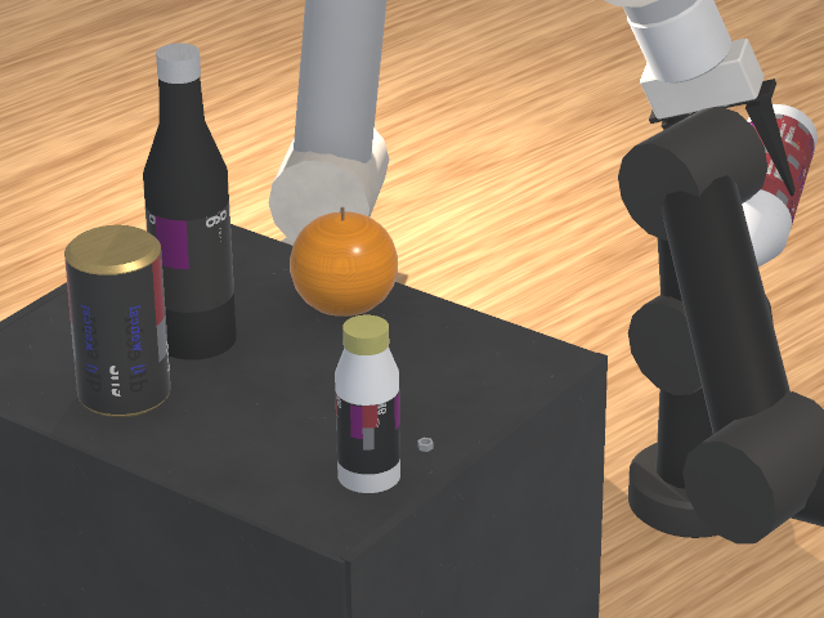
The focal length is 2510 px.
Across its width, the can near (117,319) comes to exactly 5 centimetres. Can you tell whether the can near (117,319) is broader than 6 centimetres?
no

